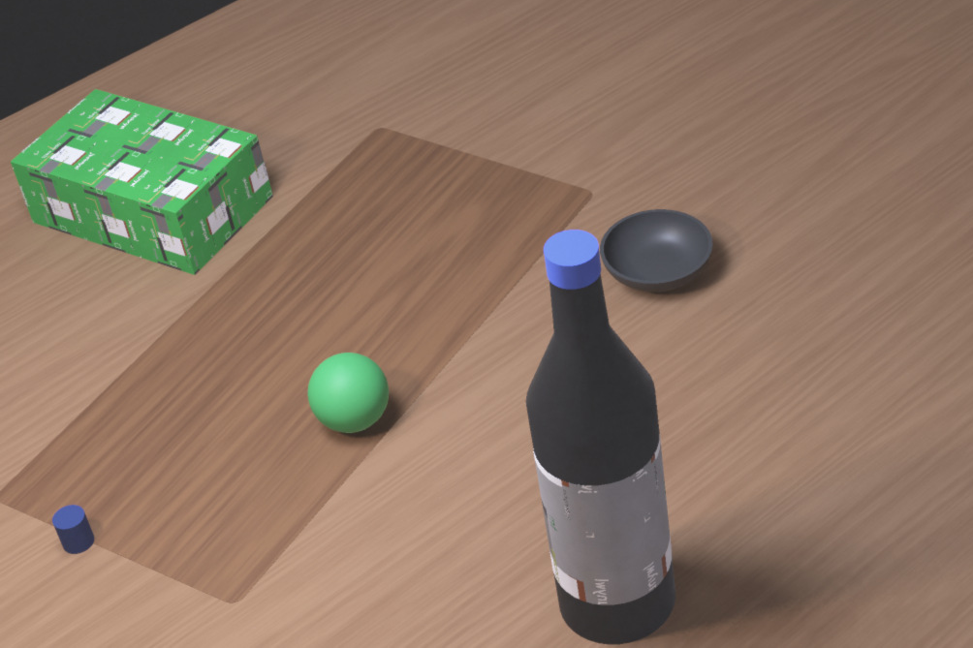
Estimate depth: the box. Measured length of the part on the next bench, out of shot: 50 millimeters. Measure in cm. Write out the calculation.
True size ≈ 18.7 cm
Edges: (32, 143), (255, 214)
Apparent size = √((255 − 32)² + (214 − 143)²) = 234 px
Focal length ≈ 1920 px
Depth = focal length × true size / apparent size = 1920 × 18.7 / 234 = 153.4 cm
